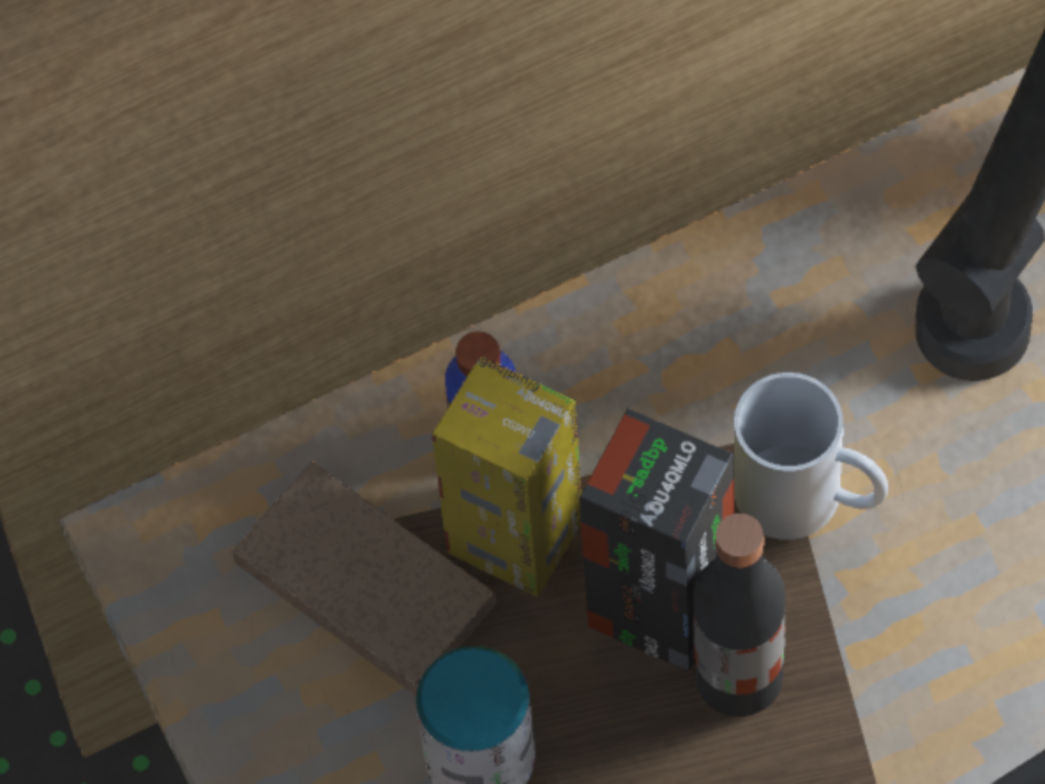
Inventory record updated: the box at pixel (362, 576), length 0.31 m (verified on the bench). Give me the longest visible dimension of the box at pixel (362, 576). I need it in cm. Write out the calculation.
Physical size: about 31.0 cm (from the question)
Answer: 31.0 cm
